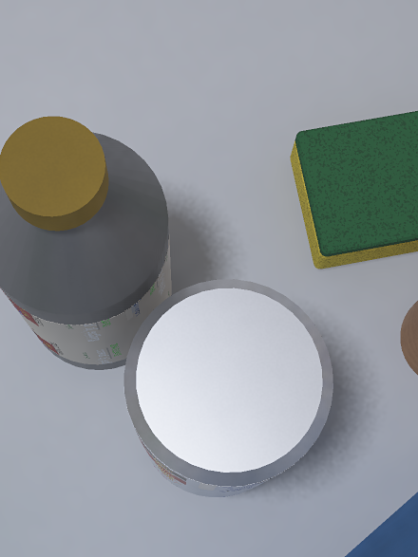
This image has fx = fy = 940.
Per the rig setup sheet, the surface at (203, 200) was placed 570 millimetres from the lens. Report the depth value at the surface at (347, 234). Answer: 530 millimetres
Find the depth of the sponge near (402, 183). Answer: 539 millimetres
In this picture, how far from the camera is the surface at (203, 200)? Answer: 570 millimetres
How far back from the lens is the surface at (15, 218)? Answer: 375 millimetres
